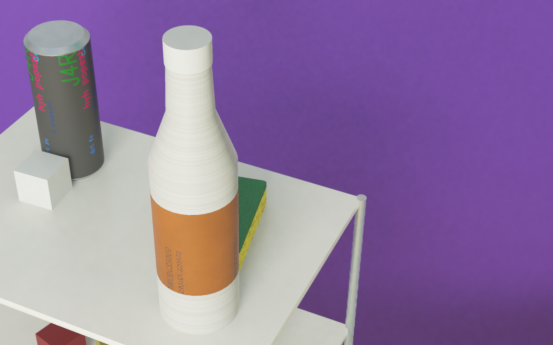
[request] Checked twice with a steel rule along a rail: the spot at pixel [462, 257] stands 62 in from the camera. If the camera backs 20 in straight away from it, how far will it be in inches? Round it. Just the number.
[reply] 82
